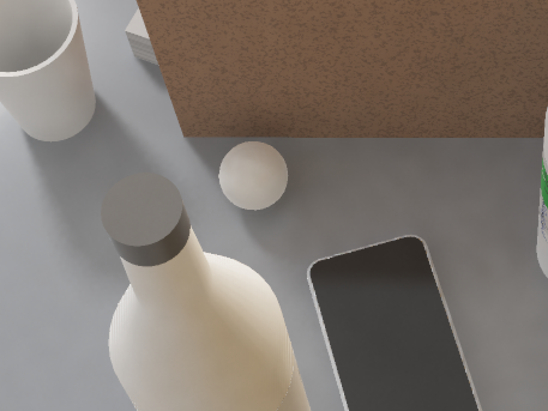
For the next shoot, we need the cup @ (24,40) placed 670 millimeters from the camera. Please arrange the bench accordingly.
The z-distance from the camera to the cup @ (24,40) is 906 millimeters.
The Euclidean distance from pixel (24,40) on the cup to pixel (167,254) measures 398 millimeters.
